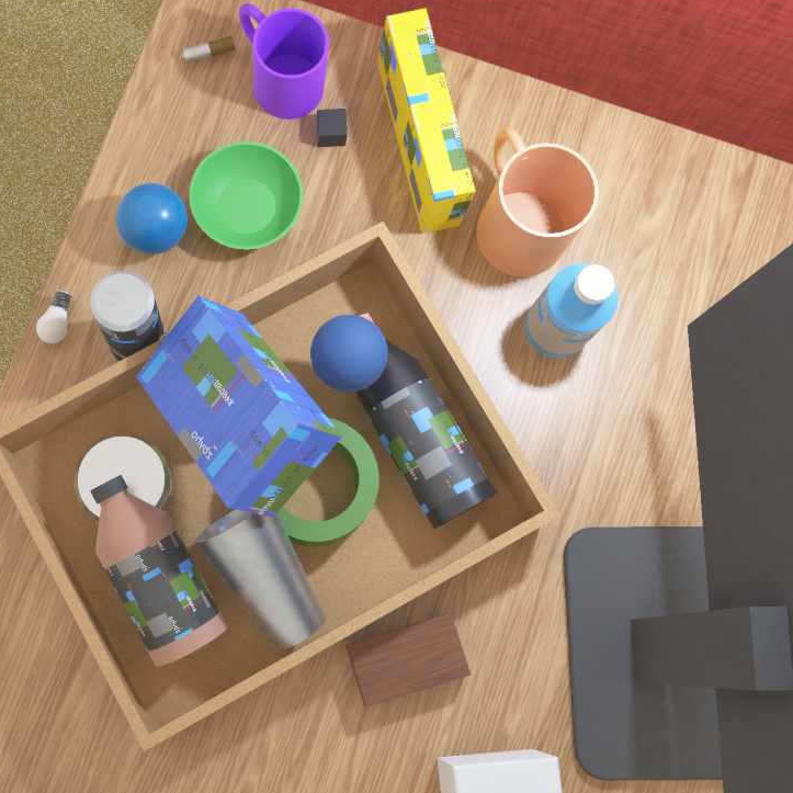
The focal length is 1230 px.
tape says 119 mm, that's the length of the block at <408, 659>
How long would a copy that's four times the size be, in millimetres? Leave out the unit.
476
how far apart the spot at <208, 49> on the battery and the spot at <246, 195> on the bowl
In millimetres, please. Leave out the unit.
186
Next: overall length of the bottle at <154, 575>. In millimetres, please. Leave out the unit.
195
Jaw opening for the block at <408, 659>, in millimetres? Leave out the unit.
68
